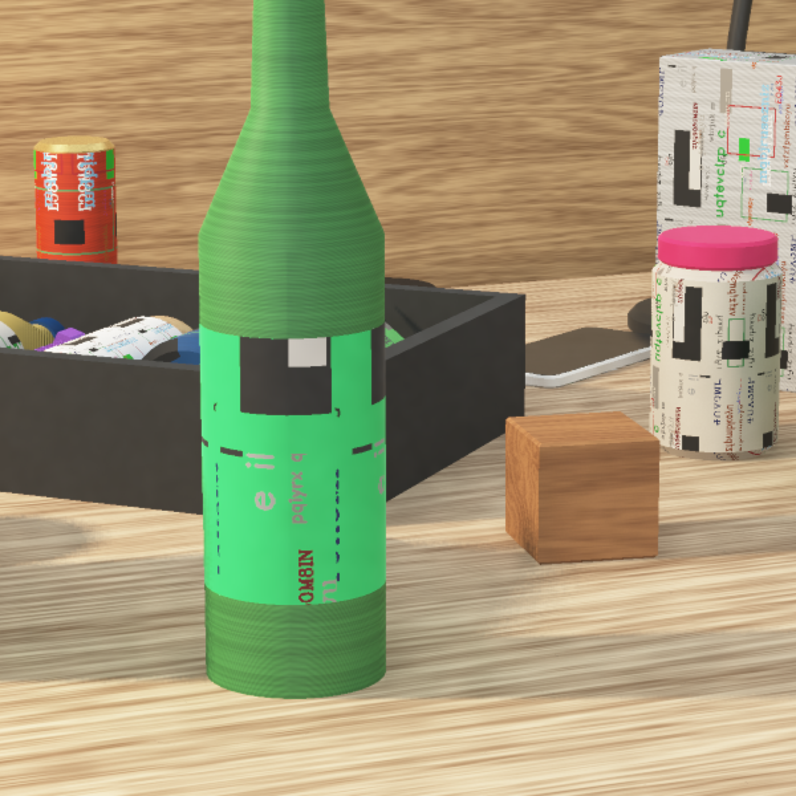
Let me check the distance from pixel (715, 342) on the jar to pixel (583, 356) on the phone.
approximately 0.26m

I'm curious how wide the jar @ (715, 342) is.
approximately 0.07m

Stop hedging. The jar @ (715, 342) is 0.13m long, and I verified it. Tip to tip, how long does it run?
0.13m

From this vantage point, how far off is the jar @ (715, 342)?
approximately 1.54m

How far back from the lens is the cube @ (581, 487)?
approximately 1.36m

